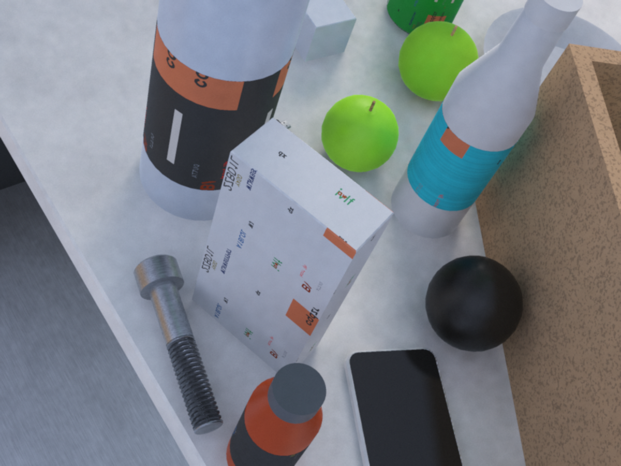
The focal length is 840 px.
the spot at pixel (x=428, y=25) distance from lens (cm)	72.3
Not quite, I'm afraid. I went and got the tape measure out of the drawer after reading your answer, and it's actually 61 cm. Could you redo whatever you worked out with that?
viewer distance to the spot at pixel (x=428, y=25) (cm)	61
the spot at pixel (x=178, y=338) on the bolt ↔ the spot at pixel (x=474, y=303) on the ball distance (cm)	17
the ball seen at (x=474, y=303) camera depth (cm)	48.3
